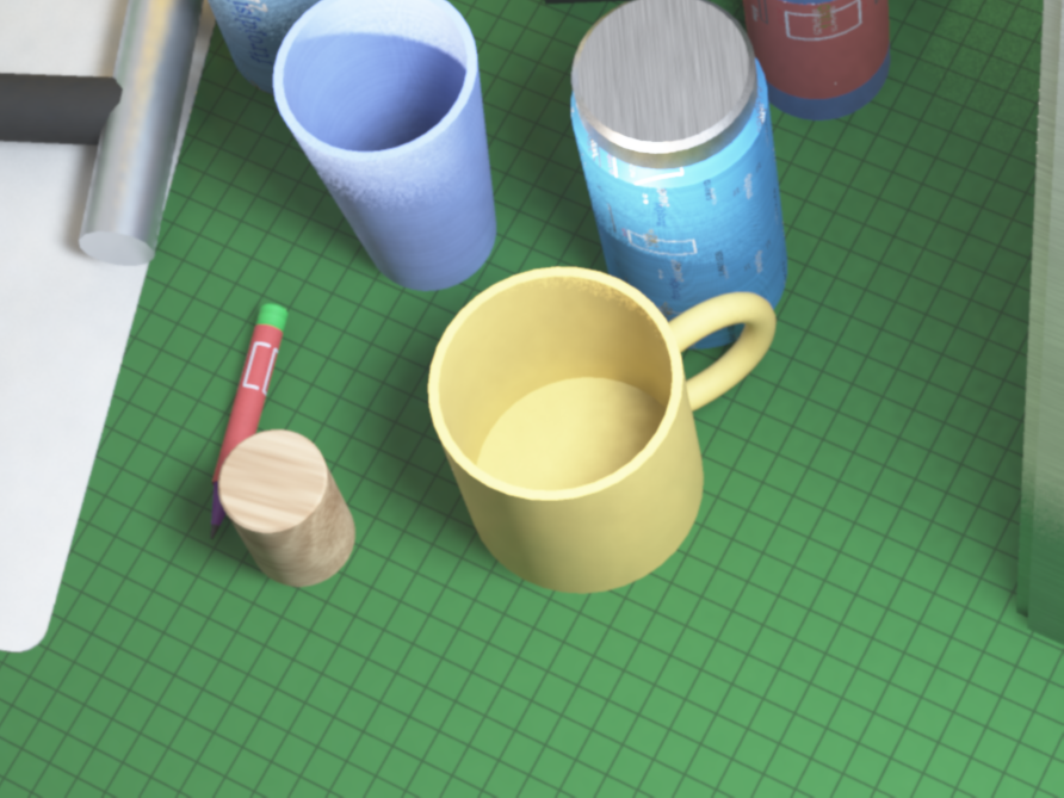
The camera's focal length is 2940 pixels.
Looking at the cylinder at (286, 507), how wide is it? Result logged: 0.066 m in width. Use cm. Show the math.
Physical size = 6.6 cm (your figure)
No estimate is needed, so the answer is 6.6 cm.
